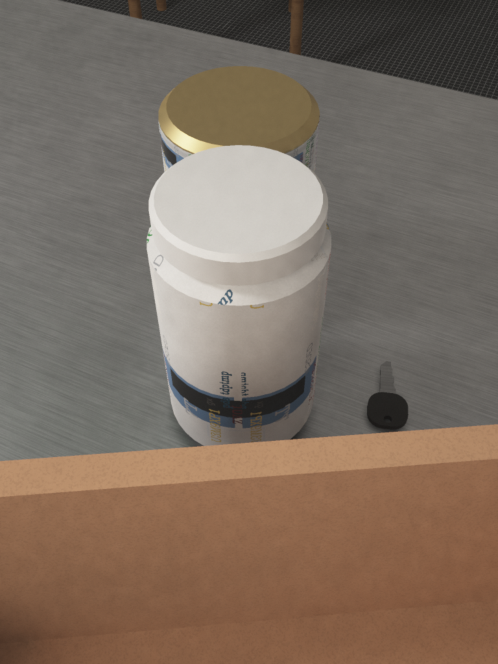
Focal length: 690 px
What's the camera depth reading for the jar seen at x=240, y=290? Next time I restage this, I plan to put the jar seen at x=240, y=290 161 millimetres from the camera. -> 239 millimetres
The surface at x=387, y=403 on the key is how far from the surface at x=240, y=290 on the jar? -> 132 millimetres
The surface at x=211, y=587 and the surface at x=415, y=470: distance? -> 94 millimetres
